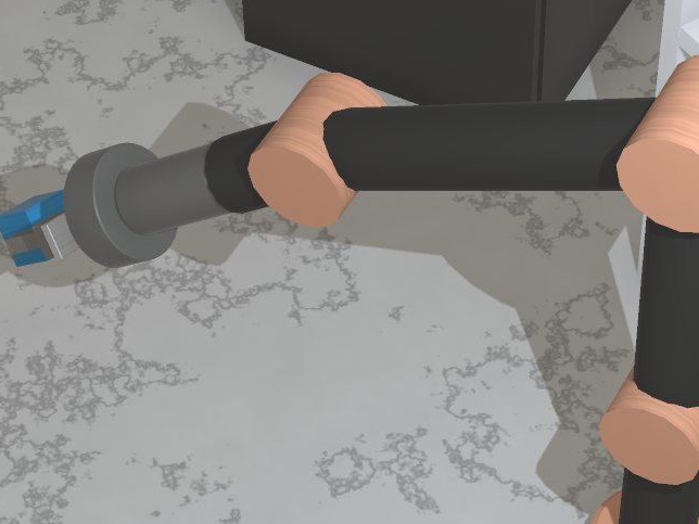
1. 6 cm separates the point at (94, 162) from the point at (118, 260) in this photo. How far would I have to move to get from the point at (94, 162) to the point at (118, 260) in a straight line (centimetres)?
6 cm
